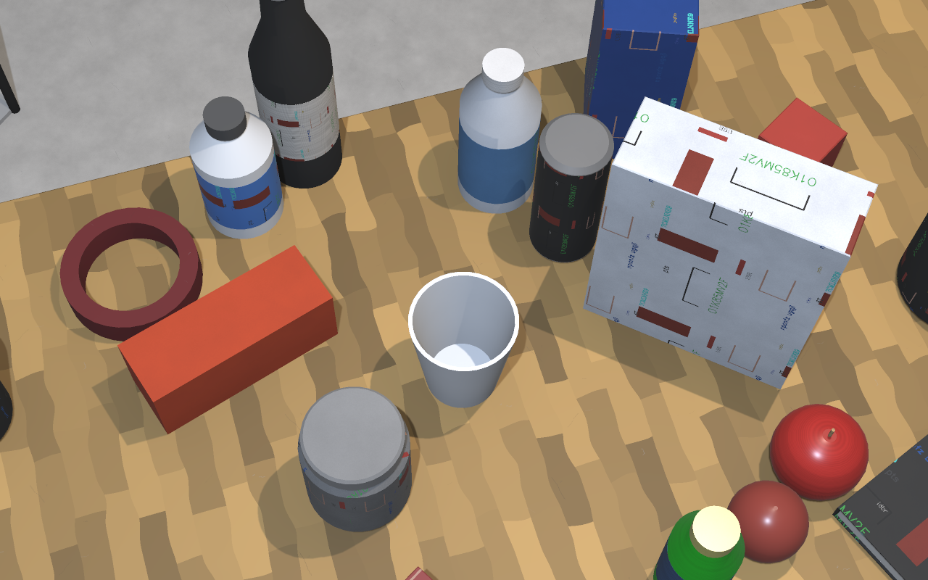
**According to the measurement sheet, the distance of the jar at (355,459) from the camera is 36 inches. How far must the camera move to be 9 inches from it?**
That comes to 27 inches.

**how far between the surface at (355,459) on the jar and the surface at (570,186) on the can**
Straight line: 9.7 inches.

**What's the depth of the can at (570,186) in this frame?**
The camera is 39.1 inches from the can at (570,186).

